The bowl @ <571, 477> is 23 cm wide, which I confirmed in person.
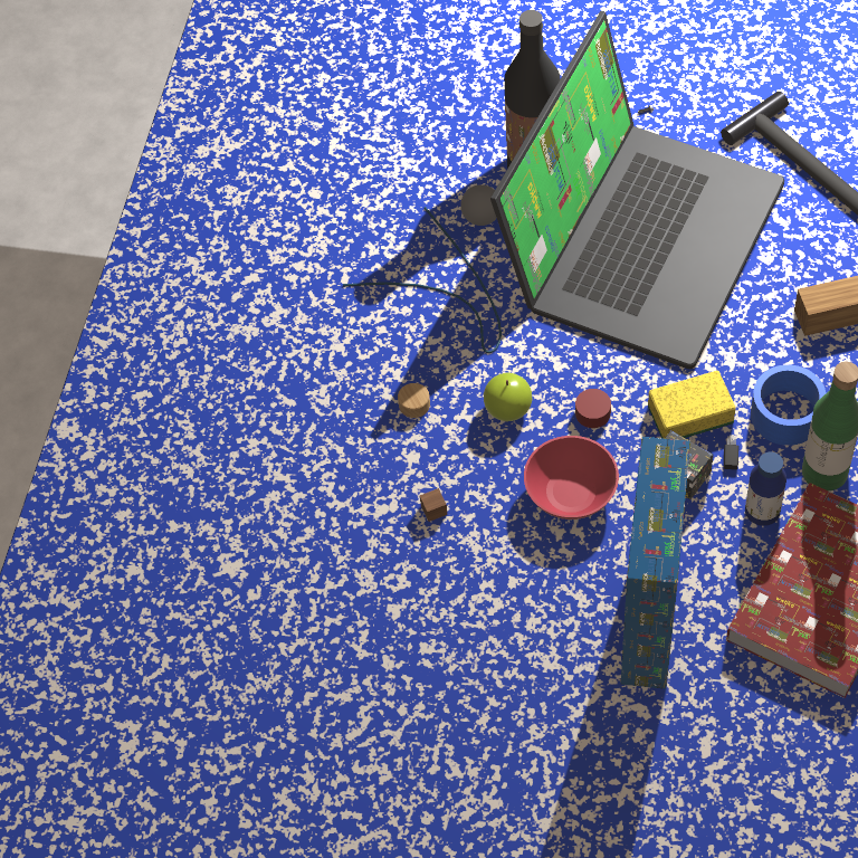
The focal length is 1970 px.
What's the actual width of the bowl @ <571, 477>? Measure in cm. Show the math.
True span = 23.0 cm (from the question)
No estimate is needed, so the answer is 23.0 cm.
